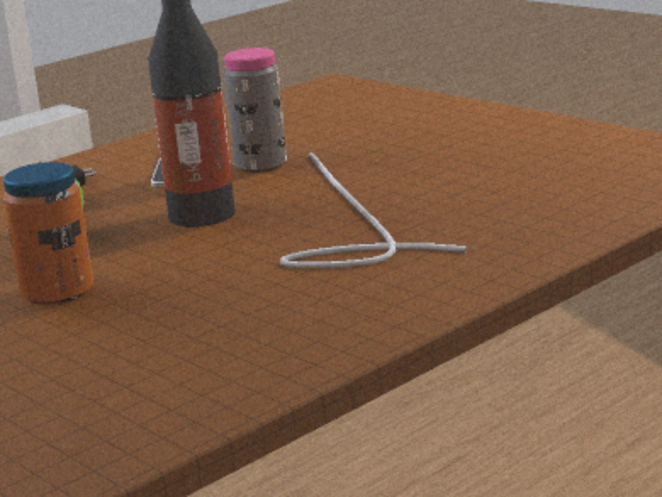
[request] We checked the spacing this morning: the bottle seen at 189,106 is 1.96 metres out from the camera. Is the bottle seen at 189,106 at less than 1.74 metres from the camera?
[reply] No
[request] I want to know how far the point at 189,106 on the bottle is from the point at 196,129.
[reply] Around 0.04 metres
